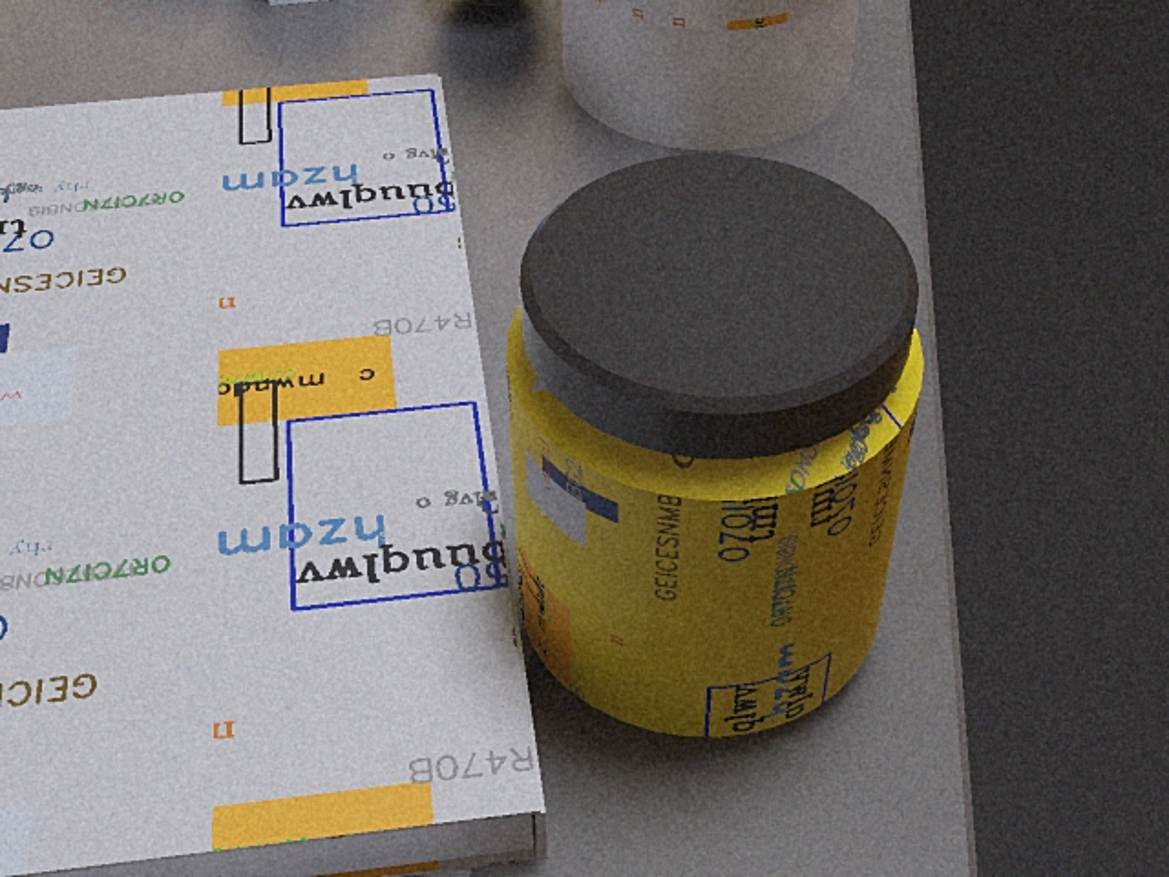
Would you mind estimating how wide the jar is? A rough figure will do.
7cm
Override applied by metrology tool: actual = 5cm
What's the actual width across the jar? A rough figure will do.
5cm
